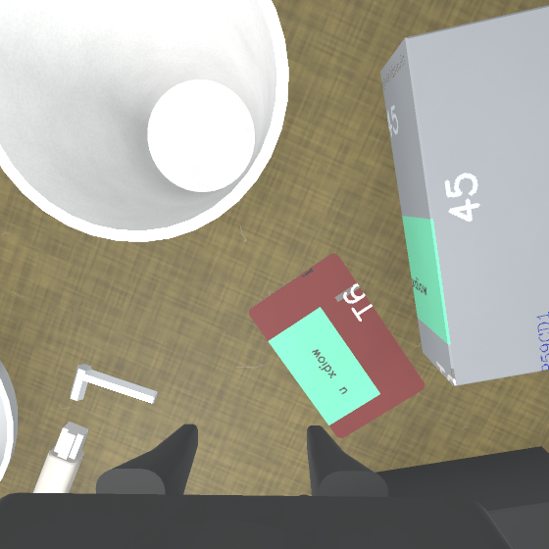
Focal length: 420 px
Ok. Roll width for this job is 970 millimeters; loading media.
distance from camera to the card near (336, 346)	213 millimeters
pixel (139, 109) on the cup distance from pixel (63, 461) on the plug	179 millimeters
